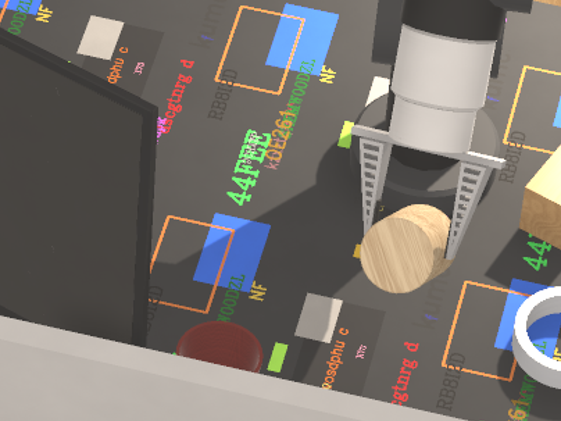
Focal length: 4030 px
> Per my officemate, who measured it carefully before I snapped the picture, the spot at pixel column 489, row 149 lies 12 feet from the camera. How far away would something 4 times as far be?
It works out to 48 feet.
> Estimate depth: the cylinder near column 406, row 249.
10 feet.
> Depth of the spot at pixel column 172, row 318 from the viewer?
It's 12 feet away.
